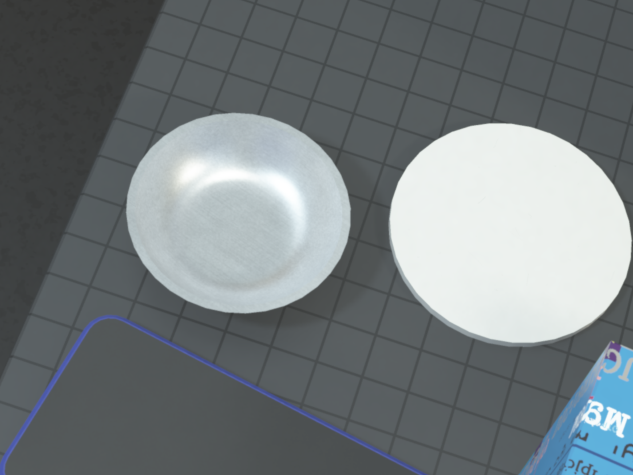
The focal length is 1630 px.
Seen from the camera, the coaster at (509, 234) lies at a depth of 61.3 cm.
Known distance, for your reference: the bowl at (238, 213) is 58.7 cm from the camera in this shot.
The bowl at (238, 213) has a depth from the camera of 58.7 cm.
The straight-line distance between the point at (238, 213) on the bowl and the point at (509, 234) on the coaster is 9.9 cm.
